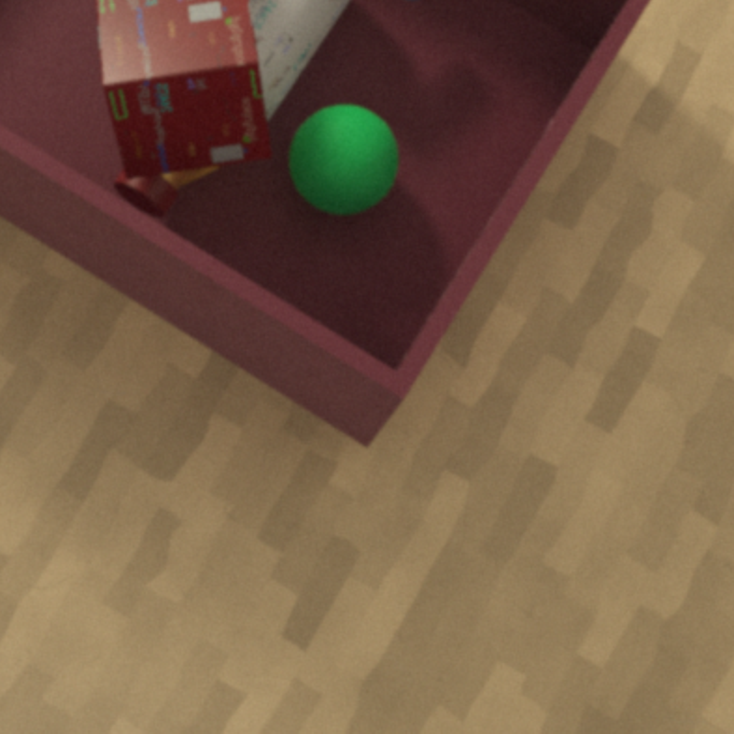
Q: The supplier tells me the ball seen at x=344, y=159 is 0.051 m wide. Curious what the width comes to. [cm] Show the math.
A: Real span ≈ 5.1 cm, as given
So the width is 5.1 cm.
